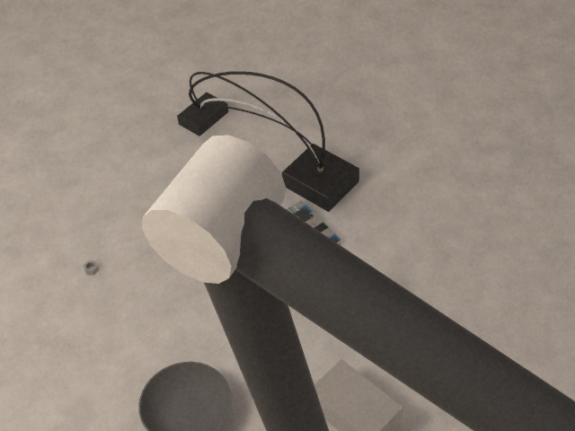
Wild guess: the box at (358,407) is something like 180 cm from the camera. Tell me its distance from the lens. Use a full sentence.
Along the camera's viewing axis, the box at (358,407) is 148.9 cm out.
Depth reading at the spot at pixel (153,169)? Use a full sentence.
The z-distance from the camera to the spot at pixel (153,169) is 195.2 cm.
